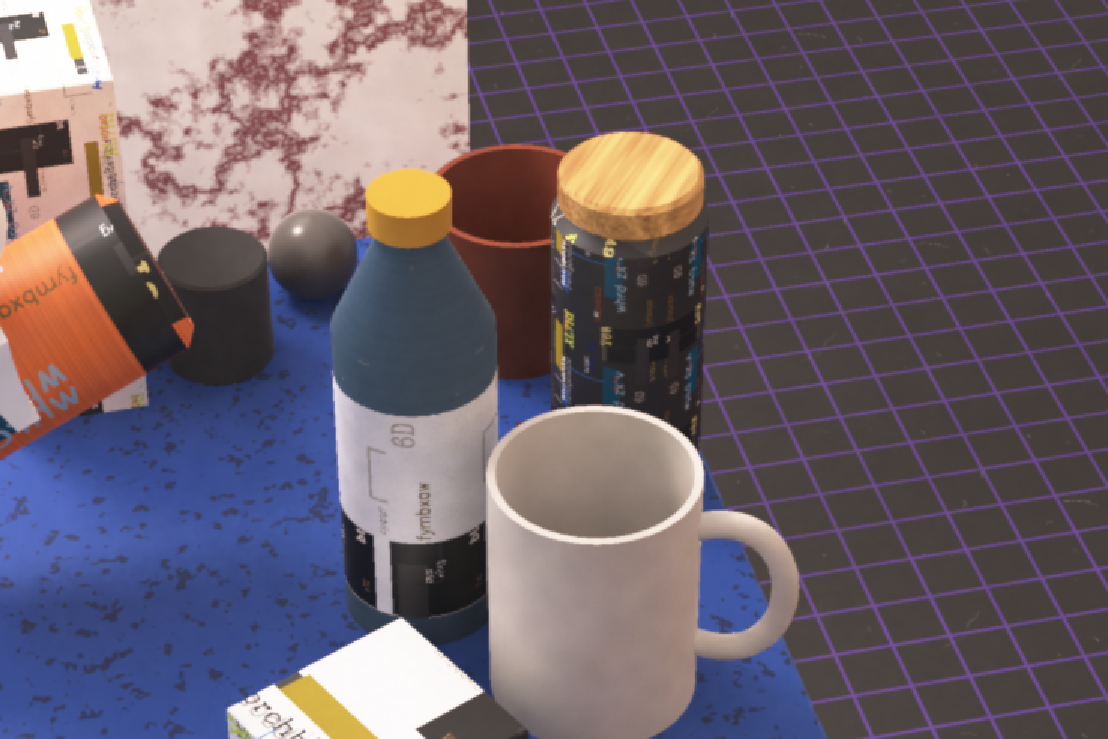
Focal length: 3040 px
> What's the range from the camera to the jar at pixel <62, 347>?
Roughly 110.9 cm.
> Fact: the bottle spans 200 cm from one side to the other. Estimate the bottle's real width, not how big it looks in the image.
About 5.9 cm, going by the photo. Is 200 cm a typo?
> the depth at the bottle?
Roughly 109 cm.
